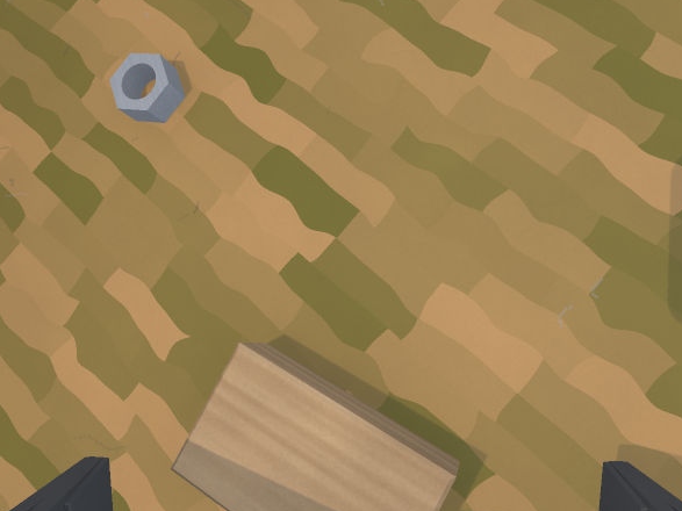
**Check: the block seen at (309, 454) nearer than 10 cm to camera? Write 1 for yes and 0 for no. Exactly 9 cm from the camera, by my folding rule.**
1

